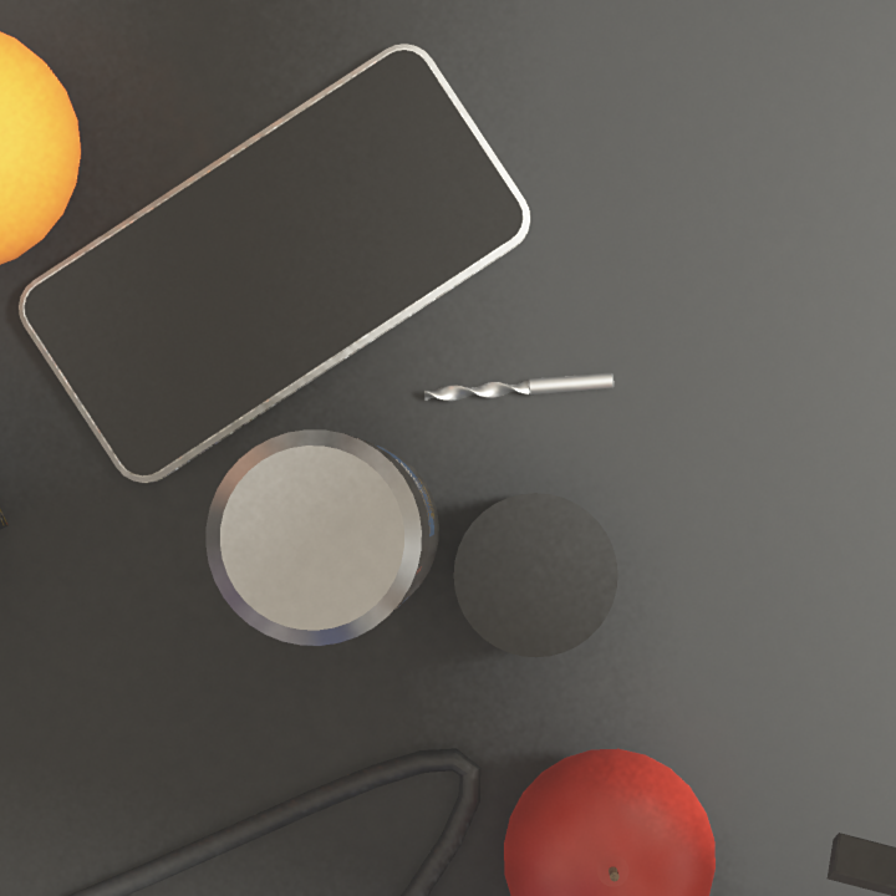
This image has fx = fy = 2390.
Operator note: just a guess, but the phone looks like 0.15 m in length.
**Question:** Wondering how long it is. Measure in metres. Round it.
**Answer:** 0.14

